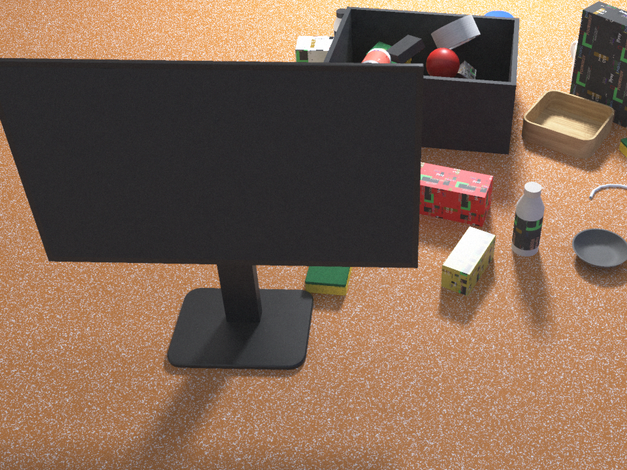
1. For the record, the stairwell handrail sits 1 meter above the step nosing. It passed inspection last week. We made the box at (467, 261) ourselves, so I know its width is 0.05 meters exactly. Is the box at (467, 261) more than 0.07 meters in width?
Nope
